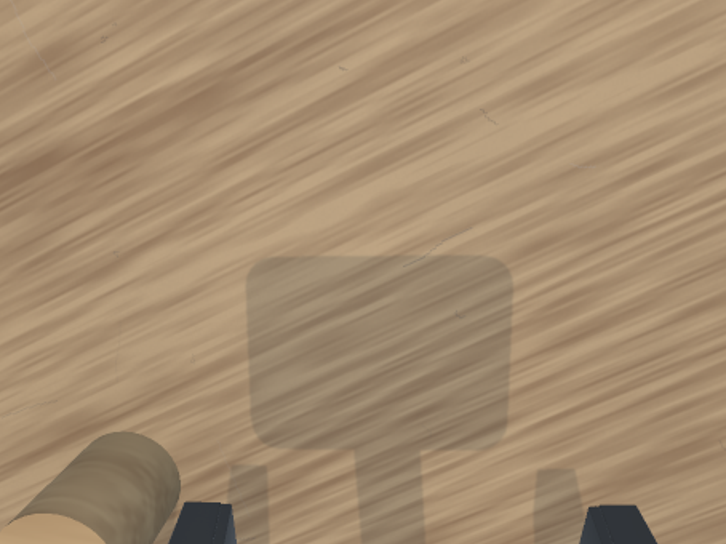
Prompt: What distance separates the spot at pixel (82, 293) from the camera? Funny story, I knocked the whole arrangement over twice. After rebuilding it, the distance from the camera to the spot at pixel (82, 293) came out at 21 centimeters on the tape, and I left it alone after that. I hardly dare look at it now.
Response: 21 centimeters.

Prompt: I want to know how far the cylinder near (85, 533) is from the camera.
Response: 16.8 centimeters.

